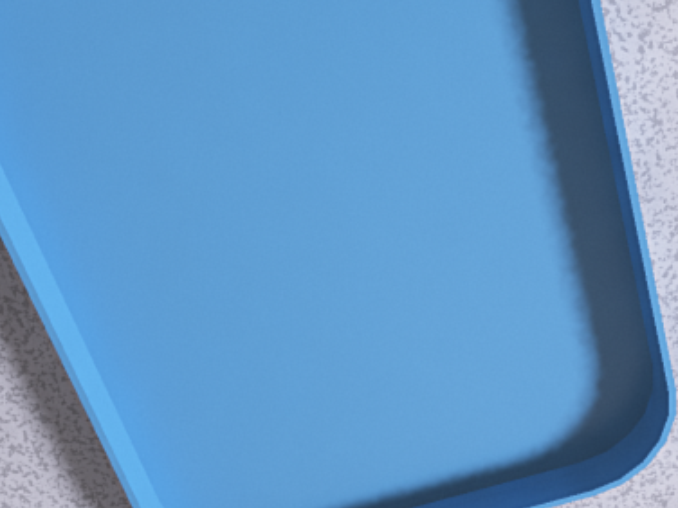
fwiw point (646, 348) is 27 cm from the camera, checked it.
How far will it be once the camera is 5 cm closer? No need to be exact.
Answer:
22 cm.
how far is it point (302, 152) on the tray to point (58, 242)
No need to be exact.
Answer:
7 cm.
